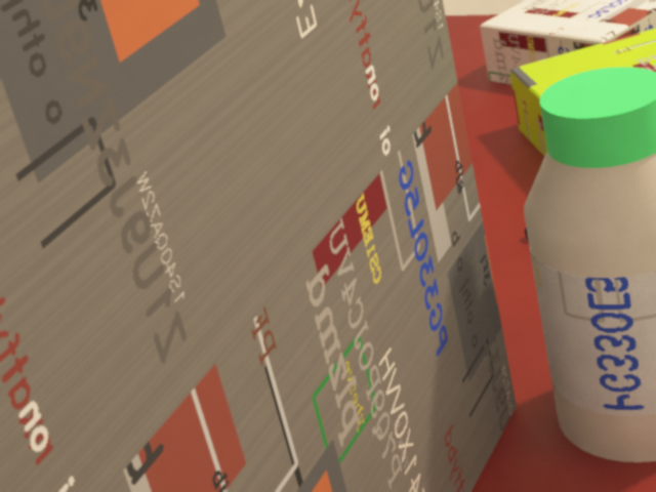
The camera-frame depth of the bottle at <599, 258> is 0.31 m.
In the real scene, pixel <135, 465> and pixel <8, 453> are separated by 0.03 m, point to point.
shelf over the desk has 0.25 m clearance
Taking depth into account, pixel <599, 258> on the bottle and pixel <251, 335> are 0.11 m apart.
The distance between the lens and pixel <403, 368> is 0.3 m.
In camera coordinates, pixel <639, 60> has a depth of 0.5 m.
